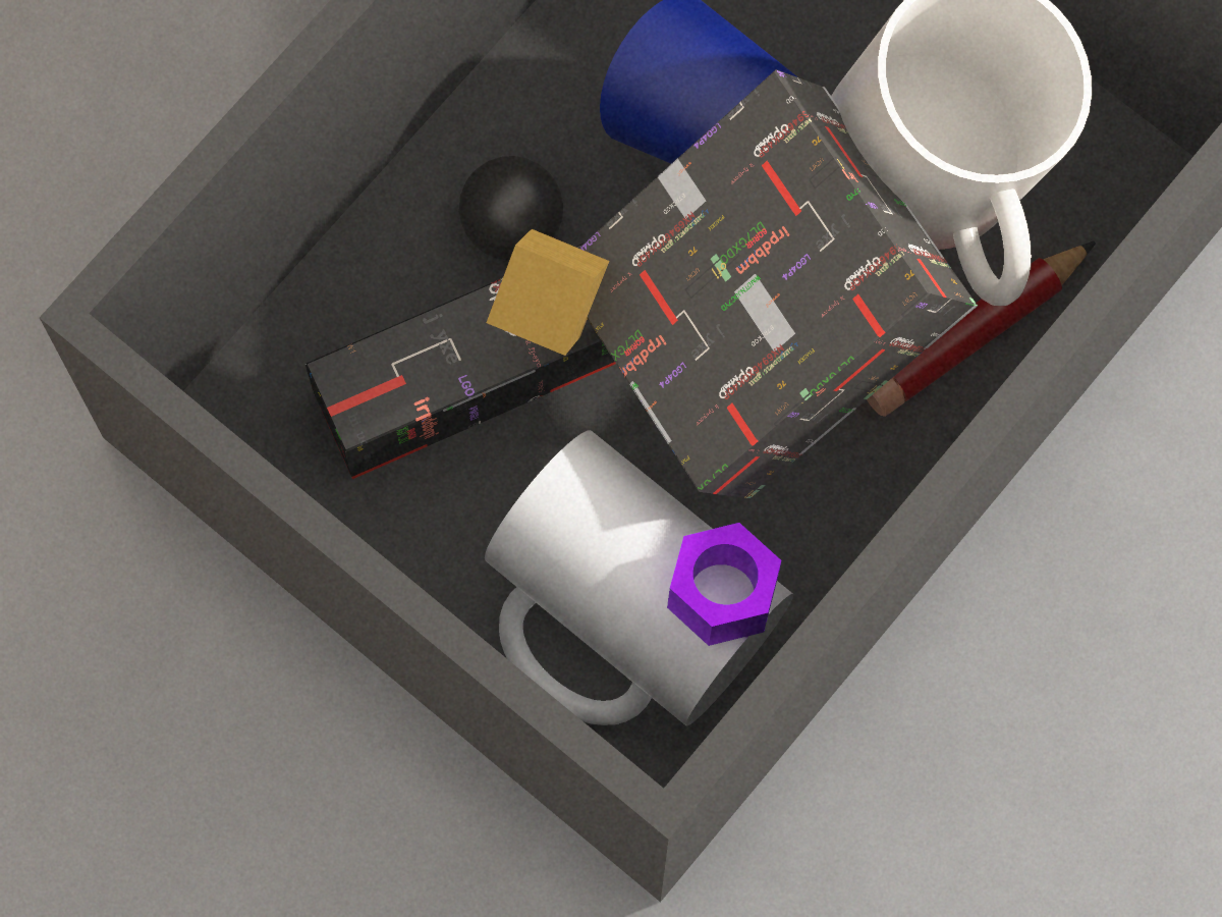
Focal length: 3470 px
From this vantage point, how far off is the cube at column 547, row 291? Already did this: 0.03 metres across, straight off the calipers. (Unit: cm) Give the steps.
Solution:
Physical size = 3.0 cm (given)
Edges: (504, 274), (589, 309)
Size in the image = sqrt((589 - 504)^2 + (309 - 274)^2) = 92 px
Depth = focal length * physical size / size in the image = 3470 * 3.0 / 92 = 113.2 cm
